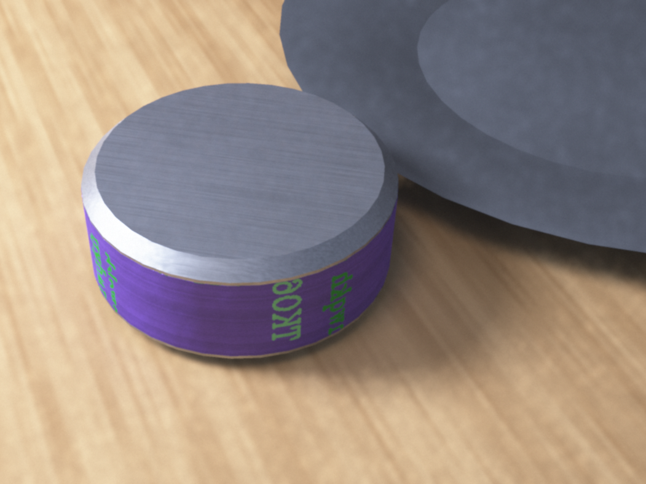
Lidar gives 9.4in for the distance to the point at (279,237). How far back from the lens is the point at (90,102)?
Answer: 13.4in.
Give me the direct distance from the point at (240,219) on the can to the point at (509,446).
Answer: 3.4in.
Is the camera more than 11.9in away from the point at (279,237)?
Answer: Nope.
